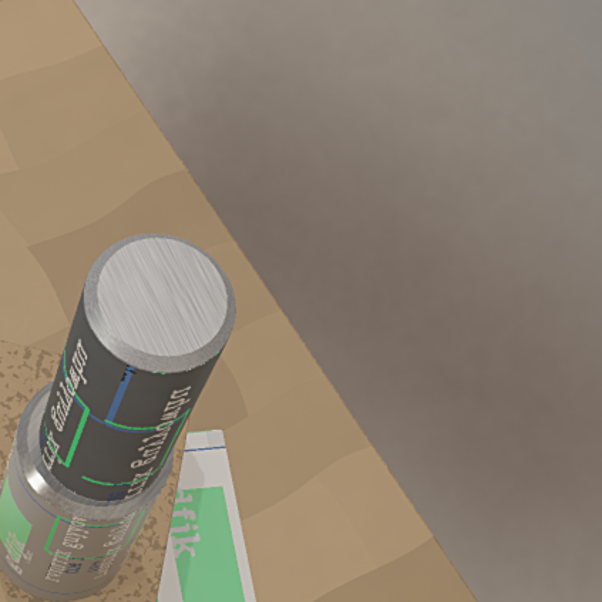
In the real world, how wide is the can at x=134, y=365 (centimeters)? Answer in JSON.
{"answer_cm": 5.1}
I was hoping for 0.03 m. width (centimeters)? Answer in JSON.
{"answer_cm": 5.1}
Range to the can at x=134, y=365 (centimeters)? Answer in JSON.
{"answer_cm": 58.7}
